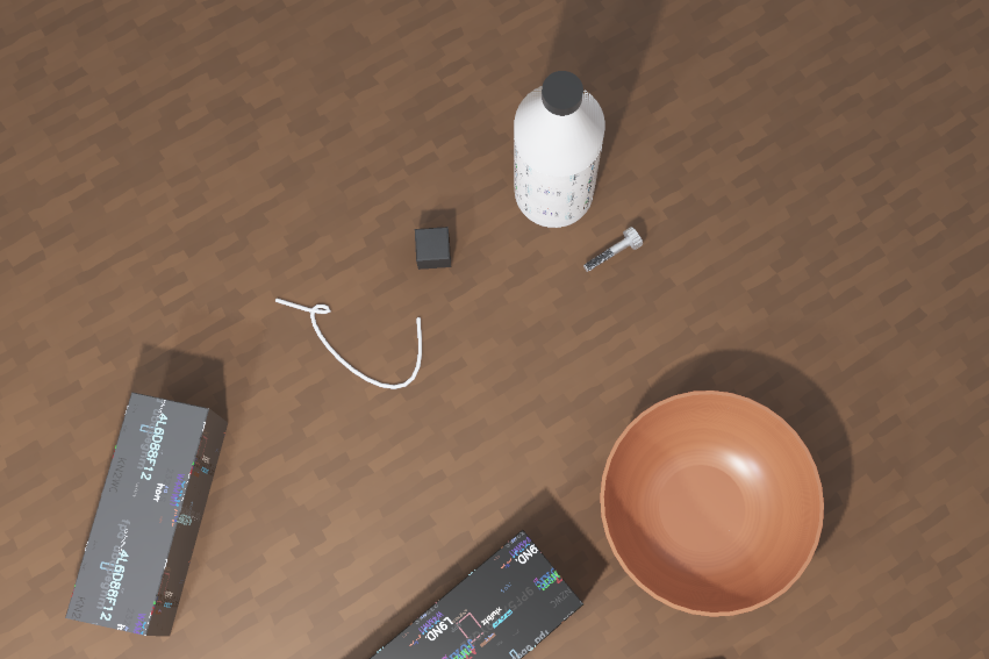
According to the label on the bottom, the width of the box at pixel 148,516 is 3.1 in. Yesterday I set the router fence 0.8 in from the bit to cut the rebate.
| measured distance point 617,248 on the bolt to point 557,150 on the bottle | 6.5 in |
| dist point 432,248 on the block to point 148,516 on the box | 12.2 in |
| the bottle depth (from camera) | 38.4 in |
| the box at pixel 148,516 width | 3.1 in |
